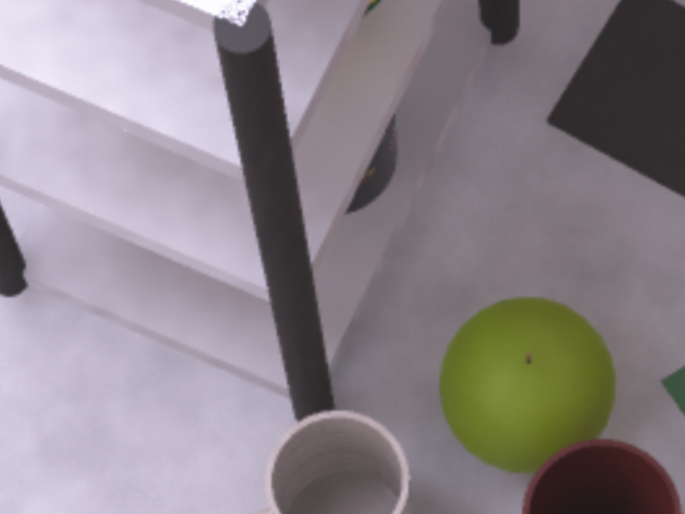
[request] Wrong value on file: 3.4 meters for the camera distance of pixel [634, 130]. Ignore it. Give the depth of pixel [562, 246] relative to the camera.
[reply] 1.6 meters
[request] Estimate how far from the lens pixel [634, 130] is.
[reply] 1.6 meters
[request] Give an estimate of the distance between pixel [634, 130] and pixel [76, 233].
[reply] 0.3 meters
